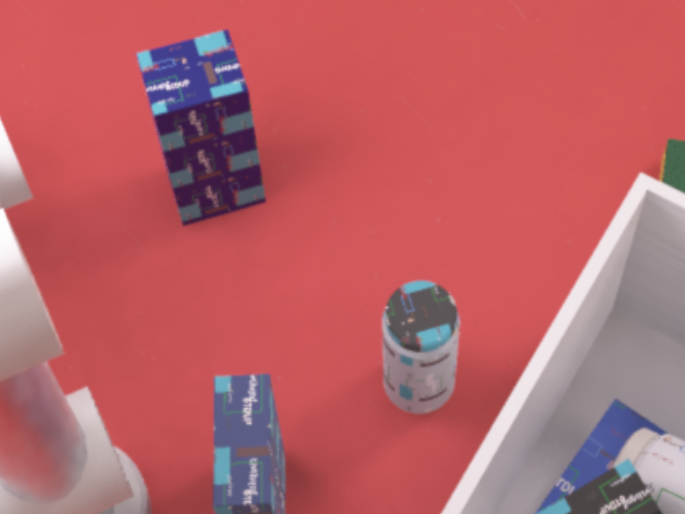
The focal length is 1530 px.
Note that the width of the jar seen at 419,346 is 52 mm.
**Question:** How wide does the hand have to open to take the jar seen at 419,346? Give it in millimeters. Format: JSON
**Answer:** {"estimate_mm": 52}

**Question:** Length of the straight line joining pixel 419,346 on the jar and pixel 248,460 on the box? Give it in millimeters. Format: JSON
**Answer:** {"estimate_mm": 147}

